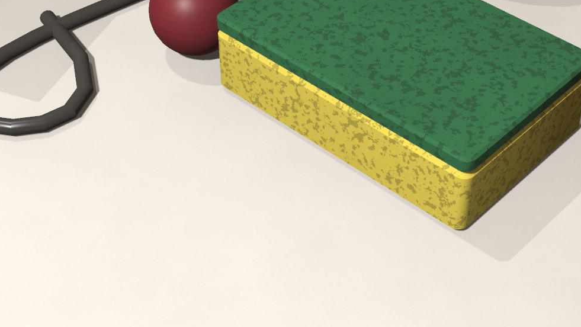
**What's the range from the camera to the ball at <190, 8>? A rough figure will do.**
39 centimetres

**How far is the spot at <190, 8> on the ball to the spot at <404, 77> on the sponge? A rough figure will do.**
8 centimetres

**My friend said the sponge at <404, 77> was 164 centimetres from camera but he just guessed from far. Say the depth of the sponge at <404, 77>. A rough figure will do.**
36 centimetres

